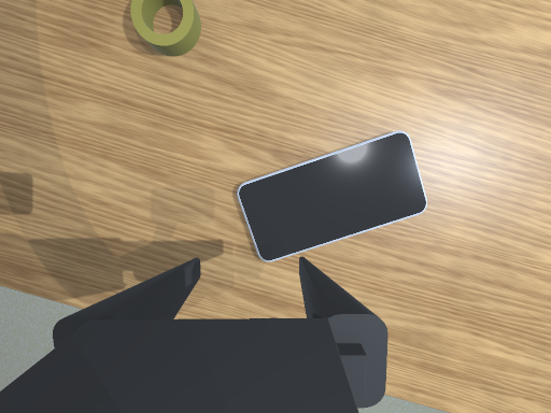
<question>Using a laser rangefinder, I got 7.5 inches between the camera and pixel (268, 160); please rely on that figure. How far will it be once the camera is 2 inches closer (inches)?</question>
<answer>5.5 inches</answer>
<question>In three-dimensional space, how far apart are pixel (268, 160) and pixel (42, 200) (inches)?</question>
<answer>Roughly 6.7 inches</answer>
